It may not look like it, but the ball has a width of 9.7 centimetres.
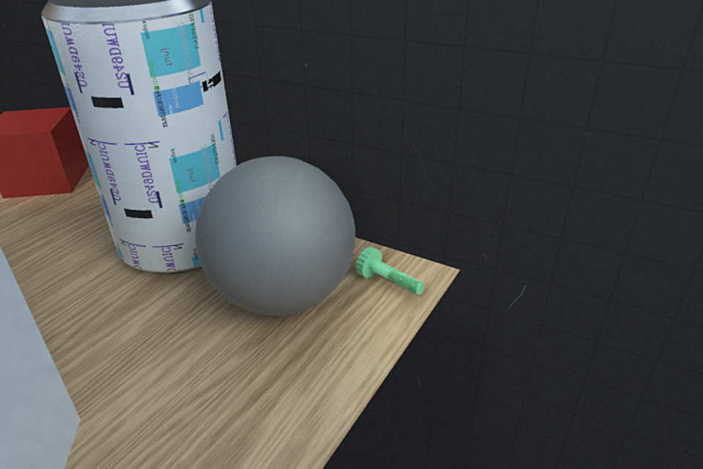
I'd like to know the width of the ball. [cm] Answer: 9.7
